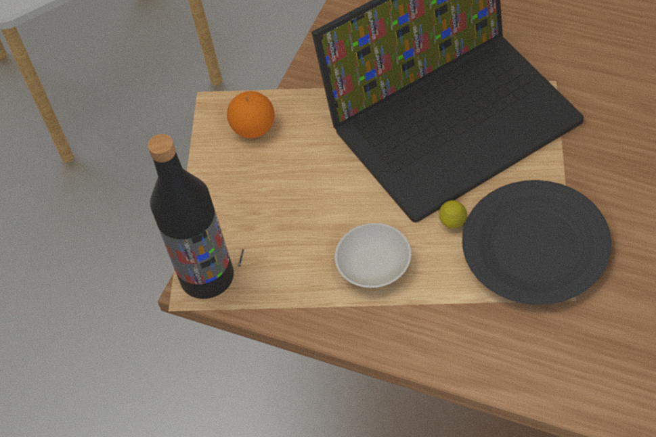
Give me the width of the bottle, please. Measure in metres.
0.07 metres
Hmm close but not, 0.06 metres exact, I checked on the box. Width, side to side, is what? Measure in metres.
0.06 metres
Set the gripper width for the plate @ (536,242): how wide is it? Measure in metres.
0.17 metres
